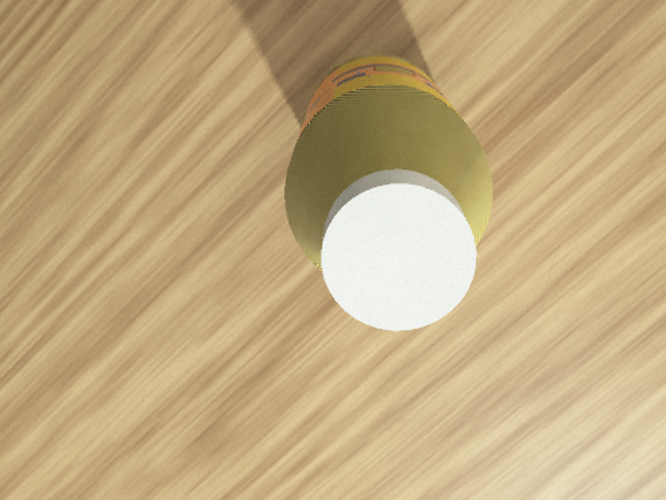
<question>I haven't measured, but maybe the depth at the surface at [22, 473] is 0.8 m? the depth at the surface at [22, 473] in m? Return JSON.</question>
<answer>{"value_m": 0.377}</answer>
